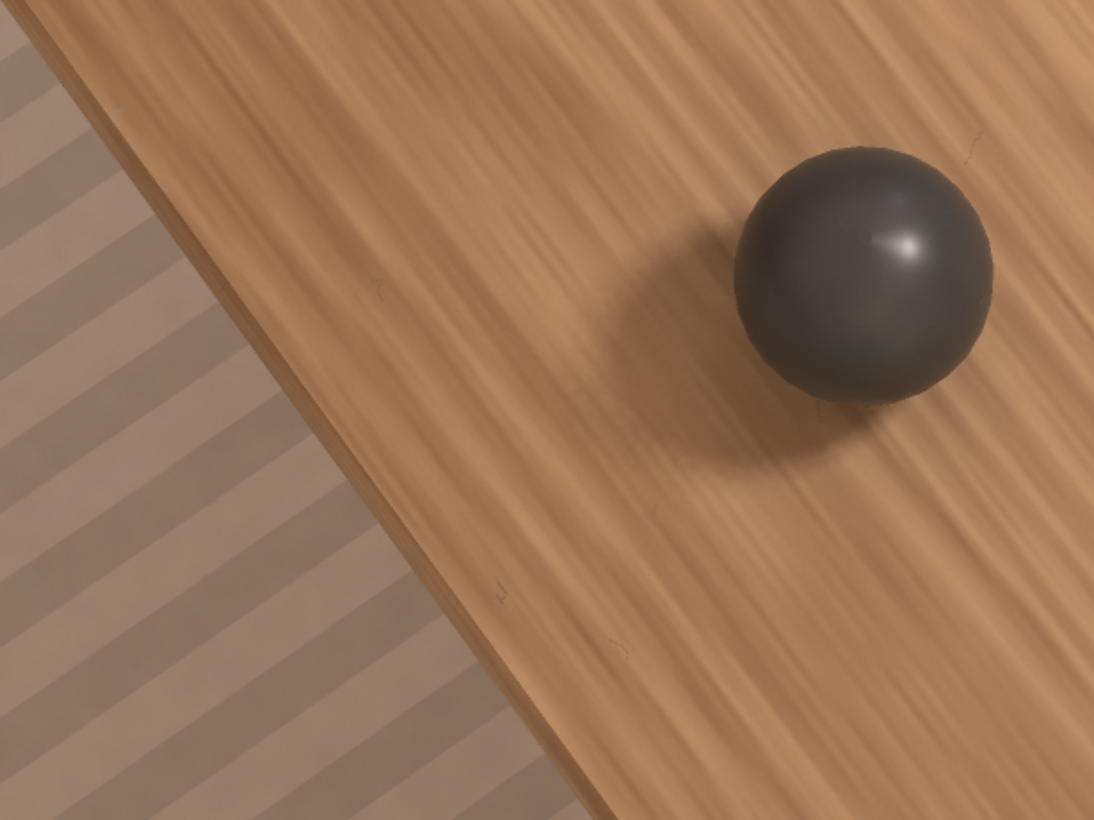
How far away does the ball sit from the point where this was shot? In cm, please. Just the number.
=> 112.8
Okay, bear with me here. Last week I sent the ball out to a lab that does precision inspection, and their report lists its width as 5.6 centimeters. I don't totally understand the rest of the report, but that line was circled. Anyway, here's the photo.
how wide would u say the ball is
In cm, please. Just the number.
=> 5.6
